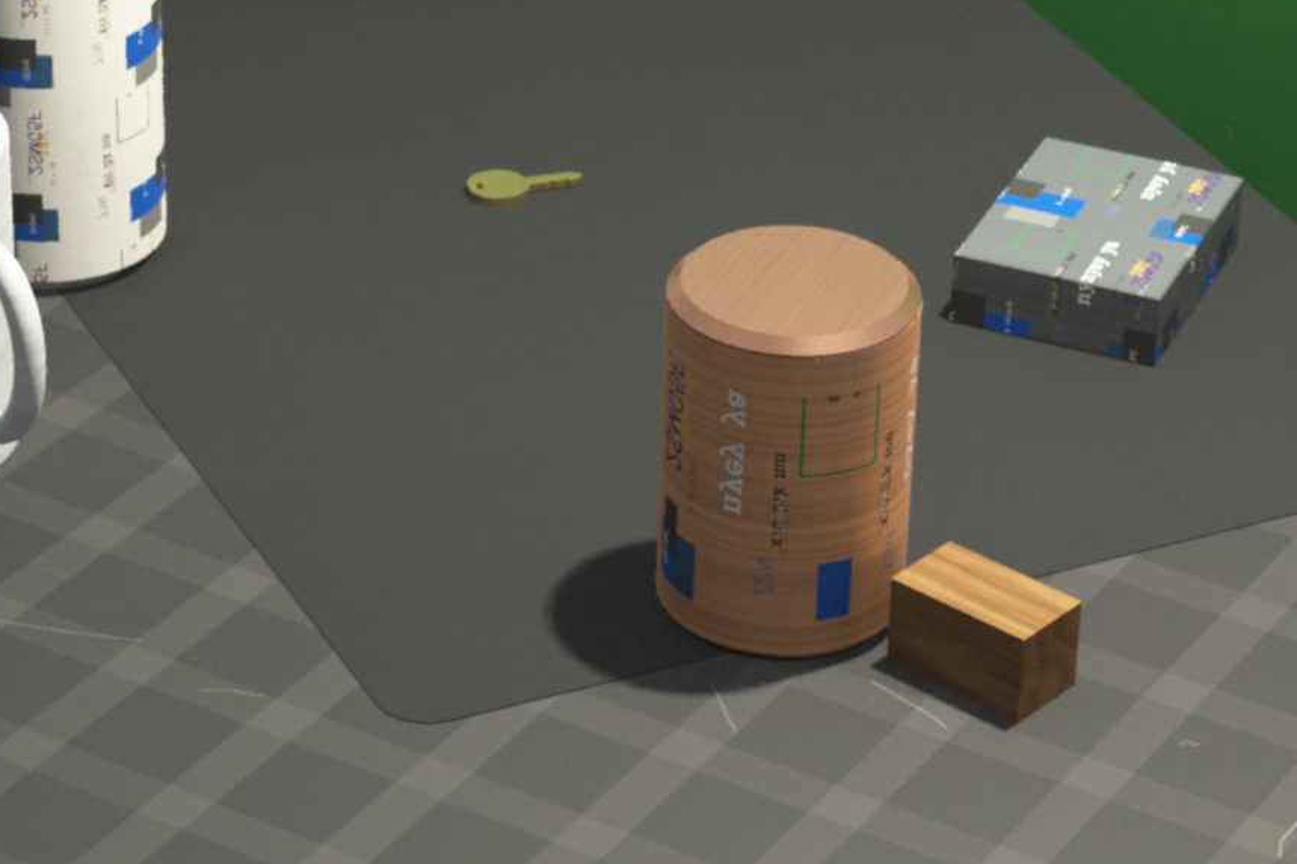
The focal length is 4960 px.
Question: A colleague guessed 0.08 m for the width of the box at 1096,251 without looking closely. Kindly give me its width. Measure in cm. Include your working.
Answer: Depth ≈ 164.3 cm
Edge pixels: (978, 223), (1214, 276)
Span in pixels = √((1214 − 978)² + (276 − 223)²) = 242 px
Real span = depth × span in pixels ÷ focal length = 164.3 × 242 ÷ 4960 = 8.0 cm
